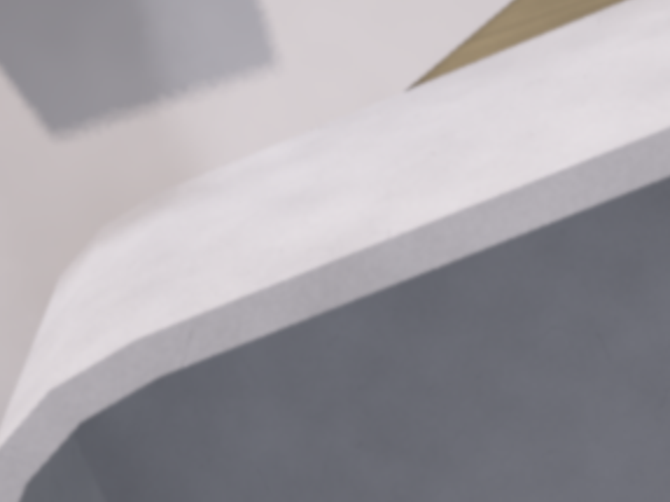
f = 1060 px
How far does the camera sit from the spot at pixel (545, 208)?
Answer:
146mm.
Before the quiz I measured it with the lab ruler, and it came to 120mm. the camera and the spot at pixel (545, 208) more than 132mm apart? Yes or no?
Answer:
No.
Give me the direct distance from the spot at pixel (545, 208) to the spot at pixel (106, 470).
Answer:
112mm.
